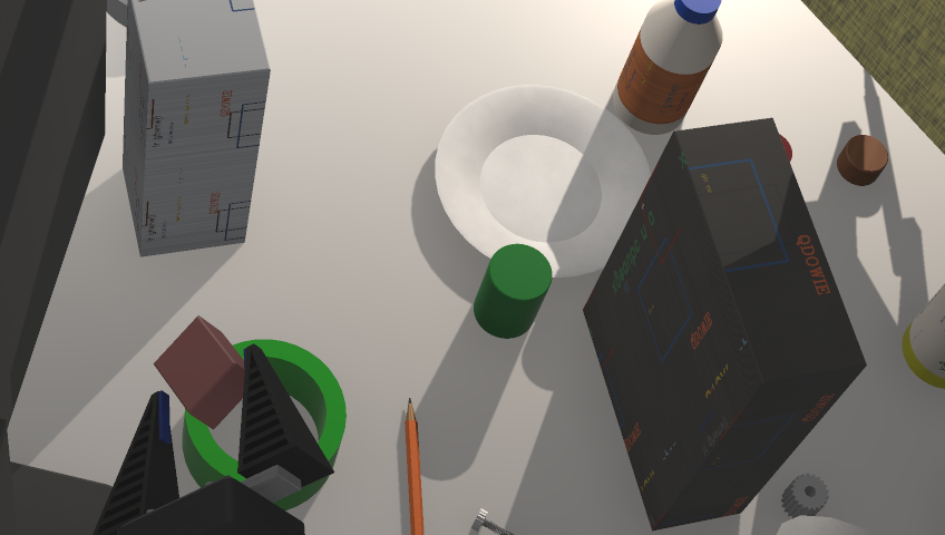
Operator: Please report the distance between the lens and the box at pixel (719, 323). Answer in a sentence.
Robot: Relative to the camera, the box at pixel (719, 323) sits at a depth of 1089 mm.
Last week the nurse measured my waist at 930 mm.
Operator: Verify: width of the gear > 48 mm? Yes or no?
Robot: no
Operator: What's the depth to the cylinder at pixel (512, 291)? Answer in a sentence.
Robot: Along the camera's viewing axis, the cylinder at pixel (512, 291) is 1247 mm out.
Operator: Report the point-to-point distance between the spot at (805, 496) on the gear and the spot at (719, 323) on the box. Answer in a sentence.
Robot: Taking depth into account, the spot at (805, 496) on the gear and the spot at (719, 323) on the box are 220 mm apart.
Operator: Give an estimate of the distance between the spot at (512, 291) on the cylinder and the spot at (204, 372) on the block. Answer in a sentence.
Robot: The Euclidean distance from the spot at (512, 291) on the cylinder to the spot at (204, 372) on the block measures 374 mm.
